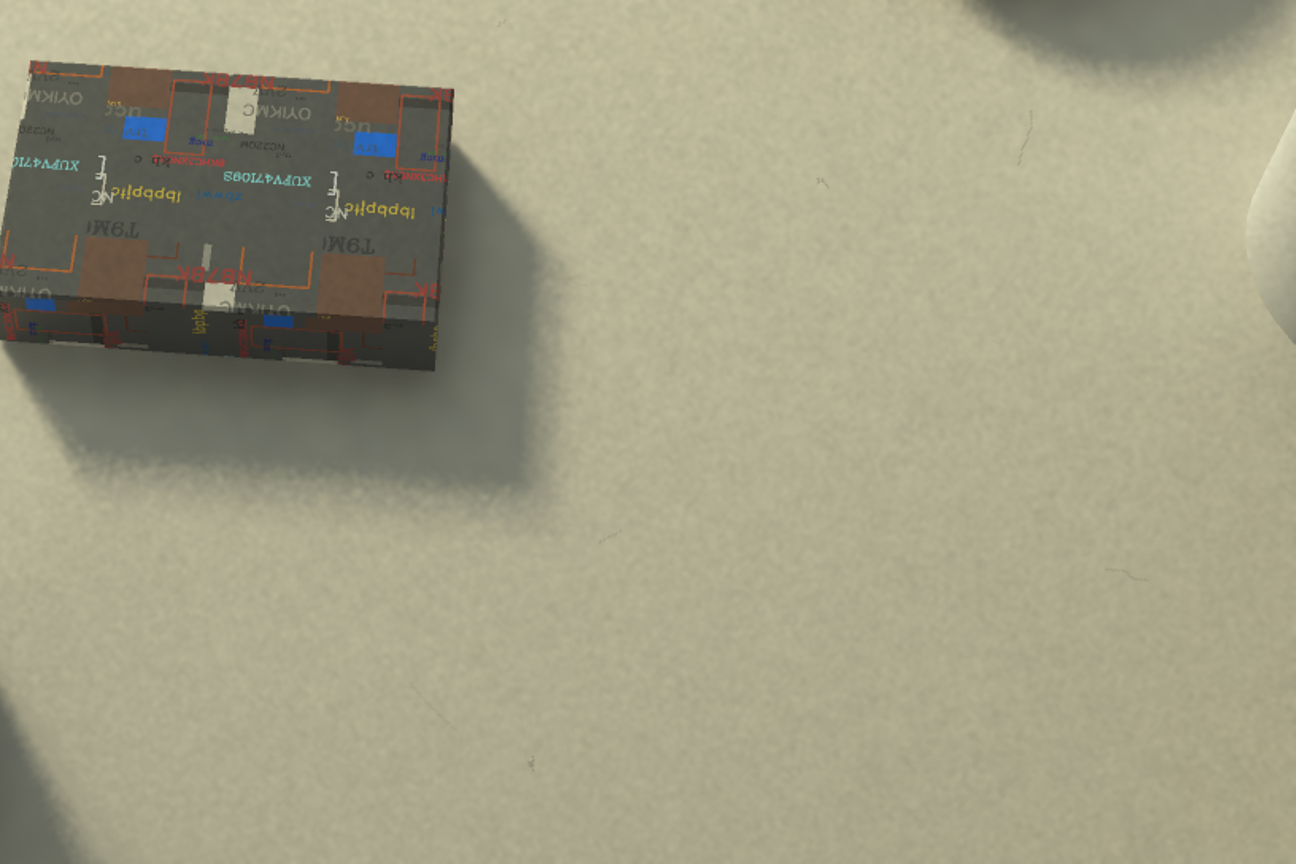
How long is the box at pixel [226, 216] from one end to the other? About 99 millimetres
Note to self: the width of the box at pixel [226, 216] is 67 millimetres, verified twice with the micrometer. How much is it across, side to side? 67 millimetres
